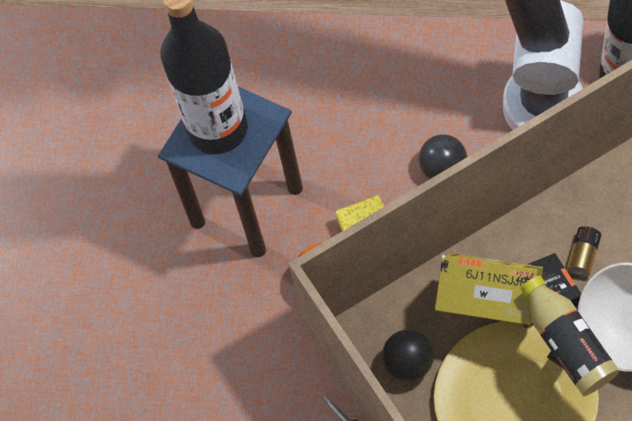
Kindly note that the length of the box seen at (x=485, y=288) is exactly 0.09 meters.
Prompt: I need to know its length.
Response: 0.09 meters

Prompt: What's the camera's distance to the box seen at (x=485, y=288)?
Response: 1.72 meters

